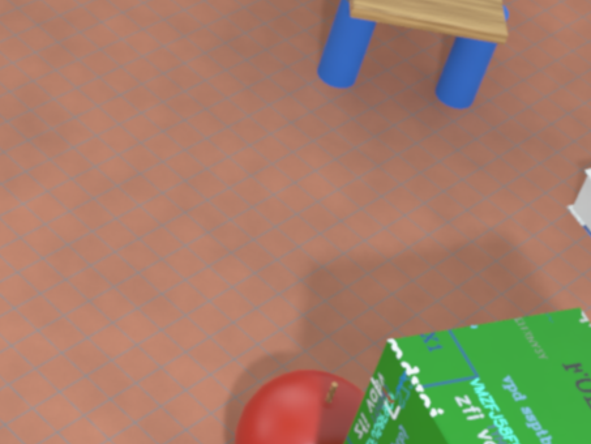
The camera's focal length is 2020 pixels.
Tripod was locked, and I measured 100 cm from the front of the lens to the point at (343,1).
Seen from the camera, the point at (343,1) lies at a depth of 100 cm.
